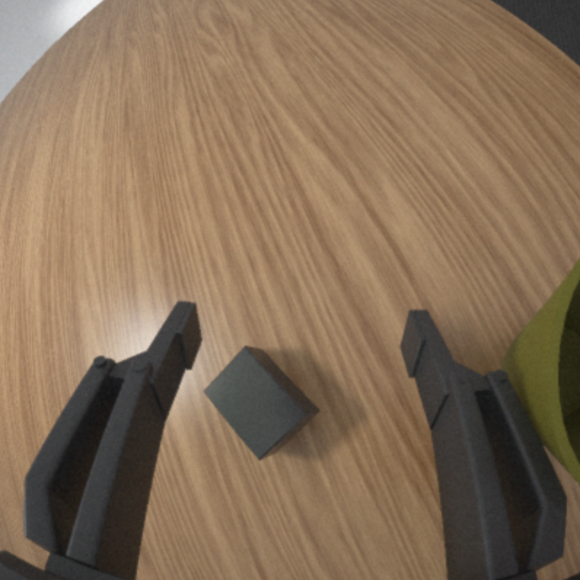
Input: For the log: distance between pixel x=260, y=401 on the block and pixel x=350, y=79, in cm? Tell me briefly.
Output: Approximately 24 cm.
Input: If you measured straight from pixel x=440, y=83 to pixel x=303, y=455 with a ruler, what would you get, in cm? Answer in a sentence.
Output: I'd say 26.6 cm.
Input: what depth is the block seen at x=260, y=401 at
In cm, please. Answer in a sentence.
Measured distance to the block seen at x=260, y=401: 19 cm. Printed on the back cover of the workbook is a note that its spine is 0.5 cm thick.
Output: The stated value is 19 cm.
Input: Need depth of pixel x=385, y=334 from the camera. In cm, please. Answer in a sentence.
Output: It's 20 cm away.
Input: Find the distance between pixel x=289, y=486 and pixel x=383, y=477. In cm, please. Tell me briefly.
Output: Straight line: 5.9 cm.
